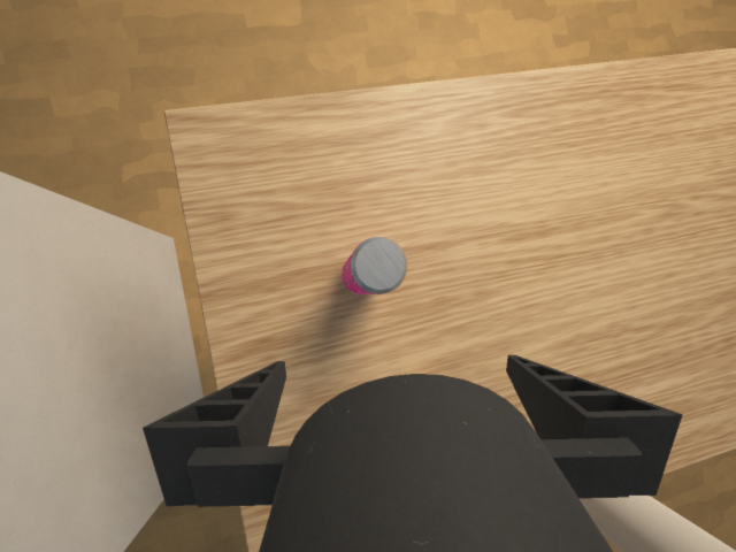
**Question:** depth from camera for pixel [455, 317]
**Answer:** approx. 43.8 centimeters

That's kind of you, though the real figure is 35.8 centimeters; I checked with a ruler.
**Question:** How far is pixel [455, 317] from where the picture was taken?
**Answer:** 35.8 centimeters

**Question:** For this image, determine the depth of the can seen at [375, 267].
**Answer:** approx. 23.6 centimeters

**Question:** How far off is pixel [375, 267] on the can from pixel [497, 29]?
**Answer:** approx. 117.9 centimeters

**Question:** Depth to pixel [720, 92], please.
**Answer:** approx. 43.1 centimeters

